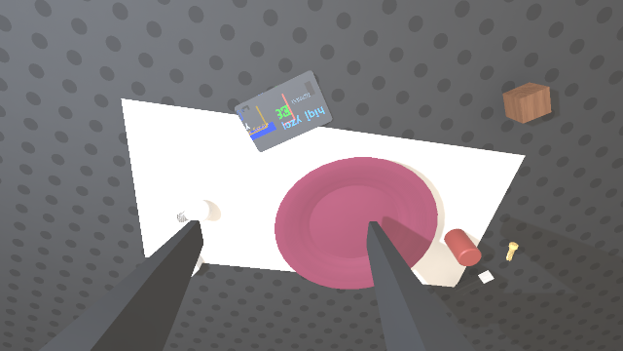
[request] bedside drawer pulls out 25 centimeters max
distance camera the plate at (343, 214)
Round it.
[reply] Approximately 34 centimeters.
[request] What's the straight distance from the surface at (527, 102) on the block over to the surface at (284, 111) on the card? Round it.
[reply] About 23 centimeters.
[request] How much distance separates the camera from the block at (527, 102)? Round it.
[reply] 26 centimeters or so.
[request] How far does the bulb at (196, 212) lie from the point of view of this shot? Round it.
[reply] I'd estimate 31 centimeters.
